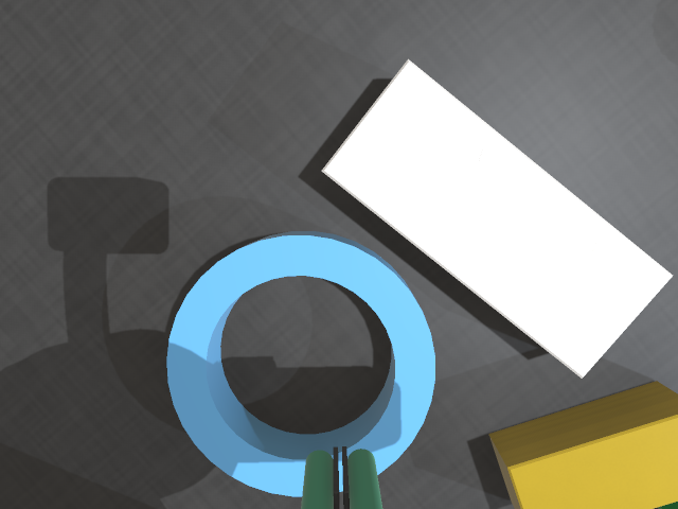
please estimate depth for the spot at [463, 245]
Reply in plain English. 20.3 cm from the camera.
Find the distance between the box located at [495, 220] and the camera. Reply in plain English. The depth is 20.1 cm.
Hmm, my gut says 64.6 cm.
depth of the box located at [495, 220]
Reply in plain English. Maybe 20.1 cm.
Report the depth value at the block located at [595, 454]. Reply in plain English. I'd estimate 21.3 cm.
